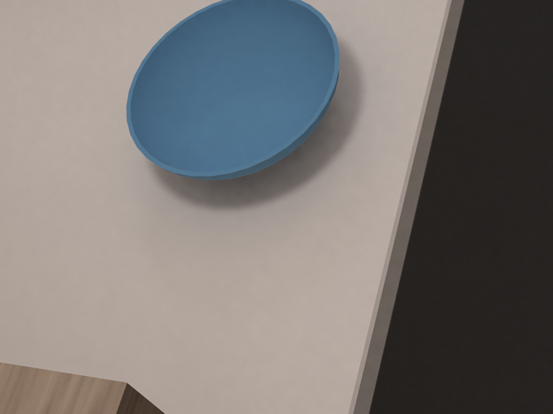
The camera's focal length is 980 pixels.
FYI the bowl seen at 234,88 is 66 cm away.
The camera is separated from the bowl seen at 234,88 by 66 cm.
